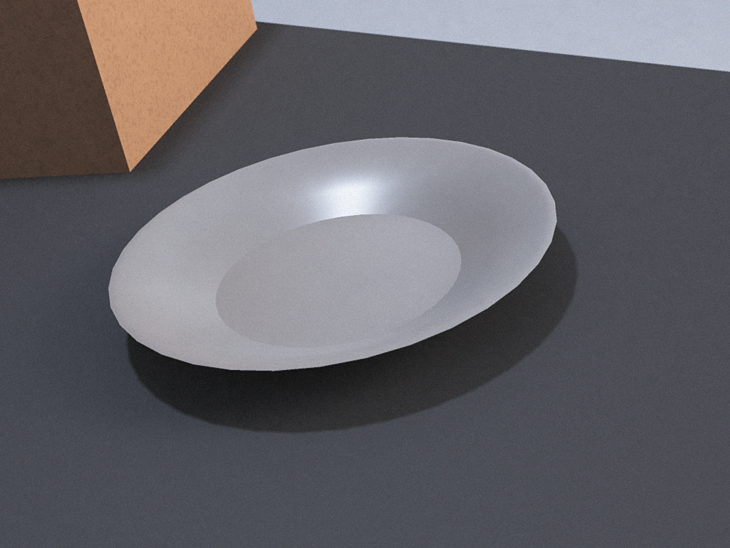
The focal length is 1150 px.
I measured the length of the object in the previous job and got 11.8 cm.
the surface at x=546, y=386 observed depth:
36.5 cm
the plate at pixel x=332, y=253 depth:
45.5 cm
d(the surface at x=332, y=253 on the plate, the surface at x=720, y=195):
15.3 cm
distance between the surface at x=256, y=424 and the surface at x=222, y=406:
1.8 cm
